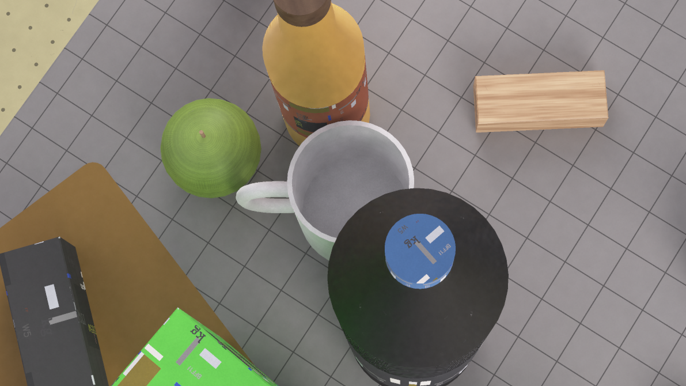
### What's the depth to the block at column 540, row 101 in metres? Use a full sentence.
The range from the camera to the block at column 540, row 101 is 0.823 m.

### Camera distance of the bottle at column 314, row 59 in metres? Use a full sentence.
Seen from the camera, the bottle at column 314, row 59 lies at a depth of 0.679 m.

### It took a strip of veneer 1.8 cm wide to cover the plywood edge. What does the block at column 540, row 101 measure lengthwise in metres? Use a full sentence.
The overall length of the block at column 540, row 101 works out to 0.09 m.

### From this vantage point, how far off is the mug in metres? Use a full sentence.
In camera coordinates, the mug has a depth of 0.836 m.

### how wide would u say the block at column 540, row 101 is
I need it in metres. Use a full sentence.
The block at column 540, row 101 measures 0.038 m across.

